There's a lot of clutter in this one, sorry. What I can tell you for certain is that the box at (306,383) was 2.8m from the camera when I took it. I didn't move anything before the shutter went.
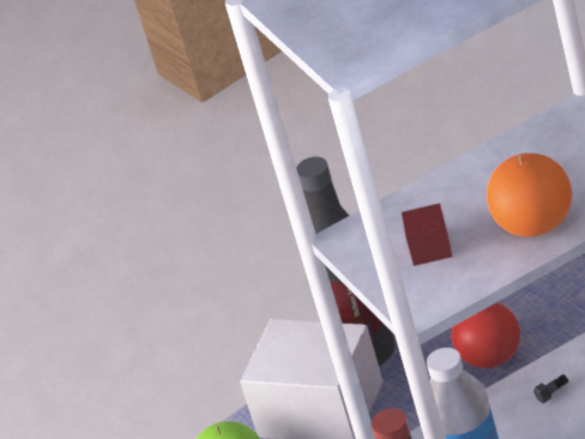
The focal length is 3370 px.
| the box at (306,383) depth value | 2.8m |
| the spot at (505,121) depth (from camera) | 4.26m |
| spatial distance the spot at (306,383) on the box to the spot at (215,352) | 1.25m |
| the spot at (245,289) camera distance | 4.12m |
